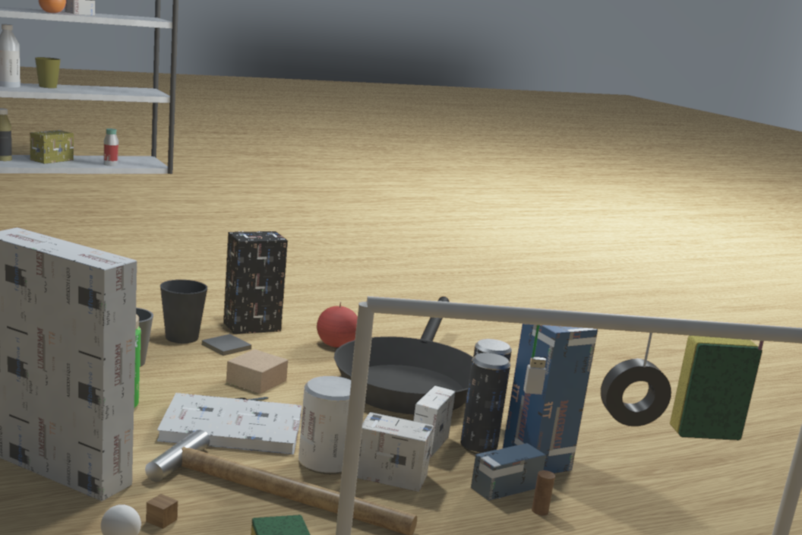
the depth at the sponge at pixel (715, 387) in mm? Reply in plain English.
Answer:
Close to 966 mm.
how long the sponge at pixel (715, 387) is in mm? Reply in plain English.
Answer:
That's around 103 mm.
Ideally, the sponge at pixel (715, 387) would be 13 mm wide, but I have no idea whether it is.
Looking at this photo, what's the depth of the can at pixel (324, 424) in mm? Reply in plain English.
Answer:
It's 1250 mm away.
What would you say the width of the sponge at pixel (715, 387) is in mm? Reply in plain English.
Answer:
Probably around 70 mm.
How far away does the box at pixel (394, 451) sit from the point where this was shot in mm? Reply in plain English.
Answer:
It's about 1248 mm away.
